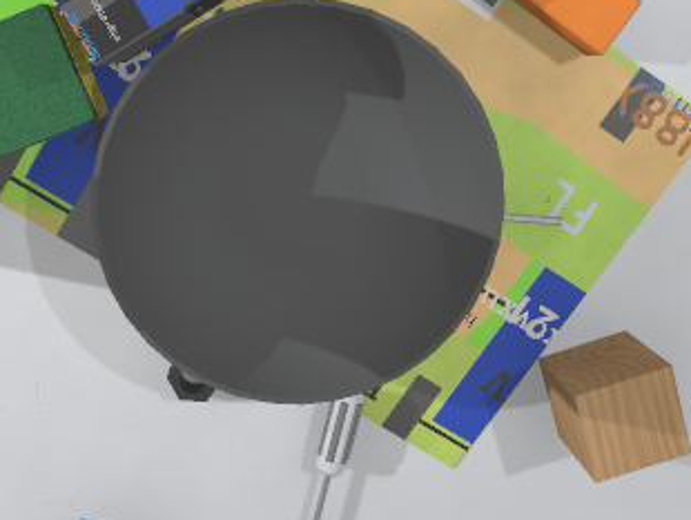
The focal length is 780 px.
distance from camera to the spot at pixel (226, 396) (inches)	17
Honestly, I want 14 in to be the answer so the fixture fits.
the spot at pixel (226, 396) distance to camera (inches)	17
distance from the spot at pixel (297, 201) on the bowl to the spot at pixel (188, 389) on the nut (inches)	5
